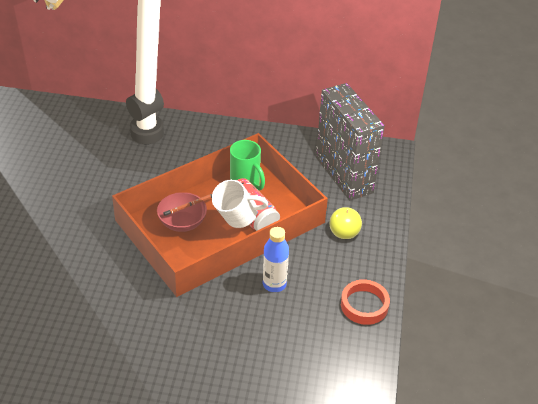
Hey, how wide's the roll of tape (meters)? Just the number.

0.09

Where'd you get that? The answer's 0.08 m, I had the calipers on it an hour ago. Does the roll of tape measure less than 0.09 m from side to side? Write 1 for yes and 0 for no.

1

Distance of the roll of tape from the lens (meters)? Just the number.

1.48

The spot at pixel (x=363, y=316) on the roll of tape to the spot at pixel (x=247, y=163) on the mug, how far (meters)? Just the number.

0.37

